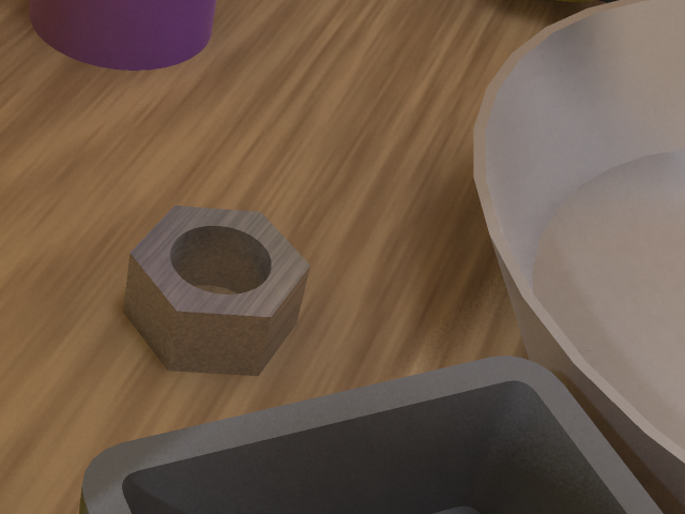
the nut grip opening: 1.7 inches
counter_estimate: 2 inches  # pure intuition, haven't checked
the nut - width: 1.7 inches
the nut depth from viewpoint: 12.3 inches
